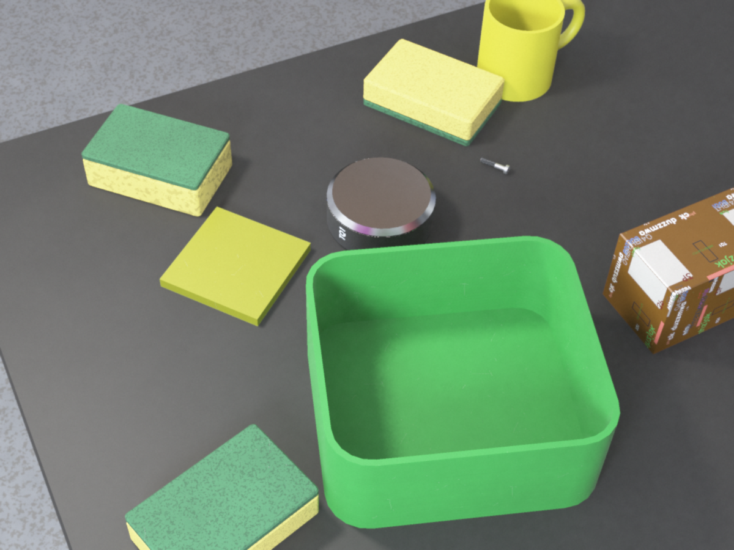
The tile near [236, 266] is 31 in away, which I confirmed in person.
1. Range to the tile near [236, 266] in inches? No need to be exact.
31 in
